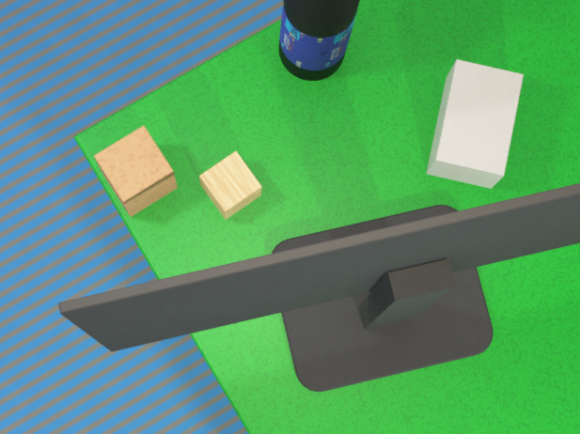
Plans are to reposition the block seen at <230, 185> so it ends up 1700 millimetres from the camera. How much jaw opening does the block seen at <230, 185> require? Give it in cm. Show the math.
Depth ~ 132.0 cm
Edge pixels: (211, 198), (250, 171)
Span in the image = sqrt((250 - 211)**2 + (198 - 171)**2) = 47 px
Focal length ~ 1230 px
Actual span = depth * span in the image / focal length = 132.0 * 47 / 1230 = 5.0 cm
